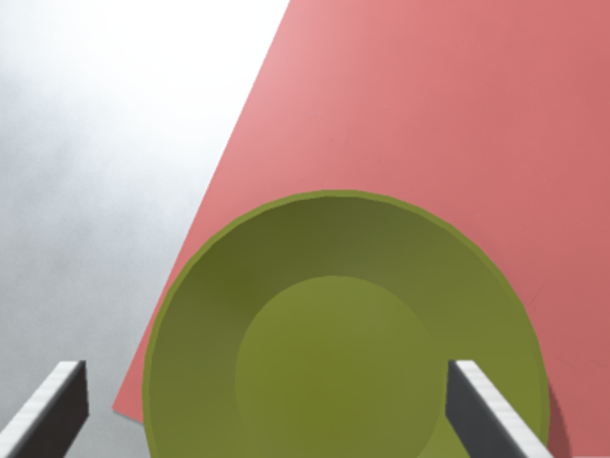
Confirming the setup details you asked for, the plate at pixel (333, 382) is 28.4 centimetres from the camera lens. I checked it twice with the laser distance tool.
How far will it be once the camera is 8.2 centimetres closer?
20.2 centimetres
